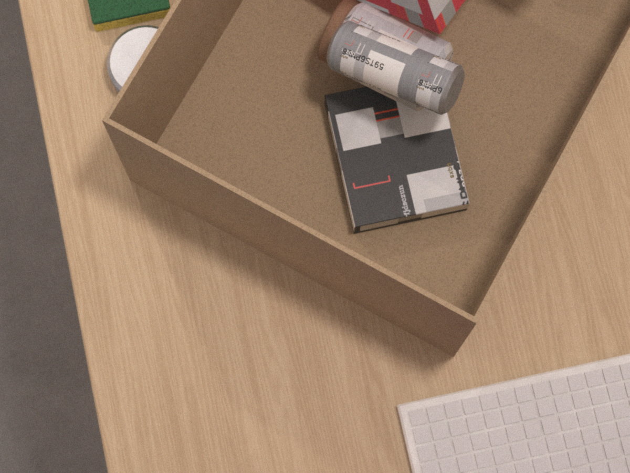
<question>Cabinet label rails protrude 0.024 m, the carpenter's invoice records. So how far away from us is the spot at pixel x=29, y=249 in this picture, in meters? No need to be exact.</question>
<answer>2.4</answer>
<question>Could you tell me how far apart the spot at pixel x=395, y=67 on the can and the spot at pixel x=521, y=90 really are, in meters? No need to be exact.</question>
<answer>0.2</answer>
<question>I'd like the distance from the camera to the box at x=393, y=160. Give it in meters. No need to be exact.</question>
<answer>1.6</answer>
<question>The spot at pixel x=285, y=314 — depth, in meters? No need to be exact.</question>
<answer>1.6</answer>
